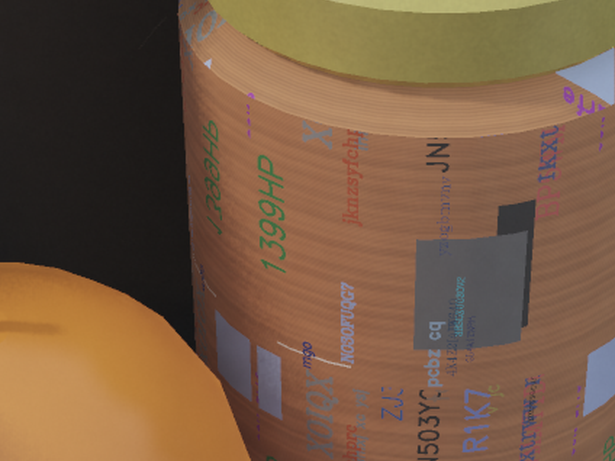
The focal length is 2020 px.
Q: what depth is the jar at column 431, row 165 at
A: Approximately 28.1 centimeters
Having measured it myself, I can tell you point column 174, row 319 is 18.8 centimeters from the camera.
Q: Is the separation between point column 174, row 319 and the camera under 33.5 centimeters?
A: Yes
